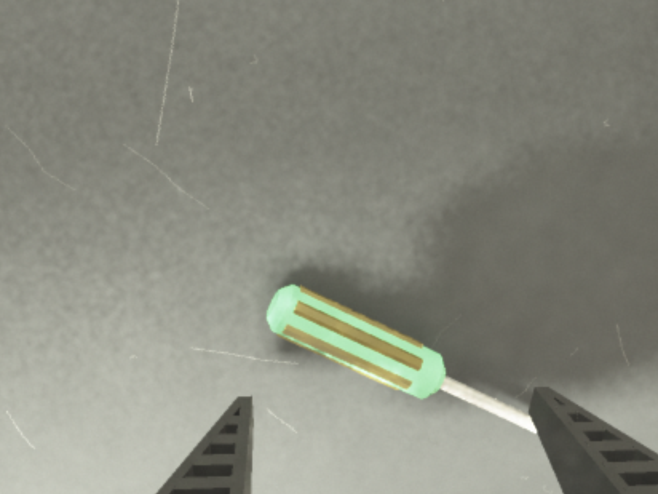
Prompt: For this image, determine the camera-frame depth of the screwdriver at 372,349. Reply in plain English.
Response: The depth at the screwdriver at 372,349 is 0.16 m.

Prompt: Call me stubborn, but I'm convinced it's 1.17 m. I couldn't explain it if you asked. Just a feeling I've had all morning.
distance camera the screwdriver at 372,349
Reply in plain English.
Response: The camera sees the screwdriver at 372,349 at a depth of 0.16 m.

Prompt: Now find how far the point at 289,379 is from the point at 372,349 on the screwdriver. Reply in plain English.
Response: The 3D distance between the point at 372,349 on the screwdriver and the point at 289,379 comes to 0.03 m.

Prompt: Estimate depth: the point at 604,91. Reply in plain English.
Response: Along the camera's viewing axis, the point at 604,91 is 0.15 m out.

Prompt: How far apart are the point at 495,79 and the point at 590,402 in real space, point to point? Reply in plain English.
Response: Measured point to point, the point at 495,79 and the point at 590,402 are 0.11 m apart.

